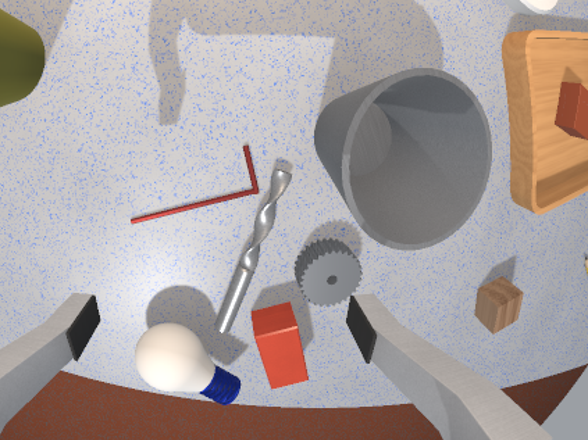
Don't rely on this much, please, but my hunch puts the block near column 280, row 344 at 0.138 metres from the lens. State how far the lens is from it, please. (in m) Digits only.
0.211
